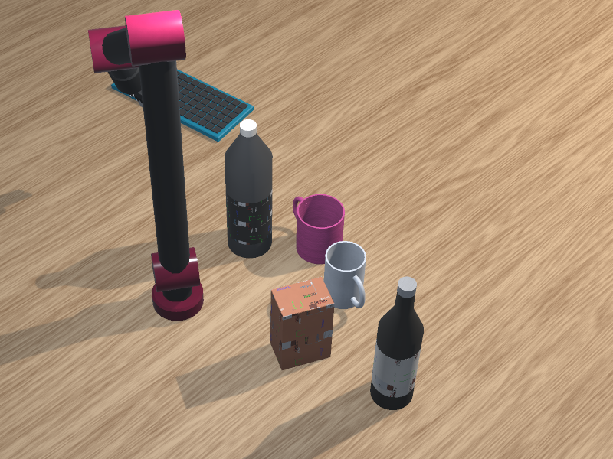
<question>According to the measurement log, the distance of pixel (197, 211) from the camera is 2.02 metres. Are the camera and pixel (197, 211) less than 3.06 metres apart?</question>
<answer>Yes</answer>
